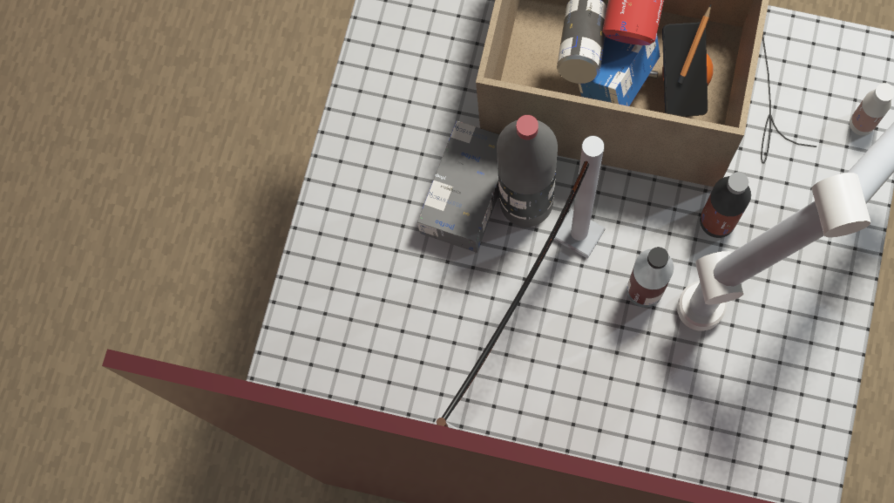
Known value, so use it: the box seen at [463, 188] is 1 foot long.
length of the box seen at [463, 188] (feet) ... 1
